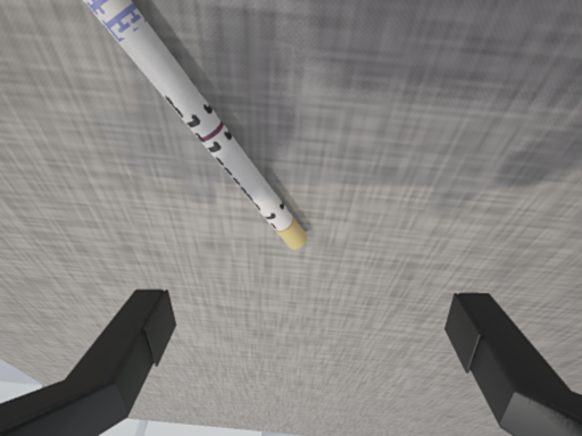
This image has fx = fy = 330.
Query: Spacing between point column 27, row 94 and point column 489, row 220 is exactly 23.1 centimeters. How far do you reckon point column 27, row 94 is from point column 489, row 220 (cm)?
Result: 23.1
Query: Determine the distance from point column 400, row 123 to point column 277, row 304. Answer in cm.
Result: 17.6
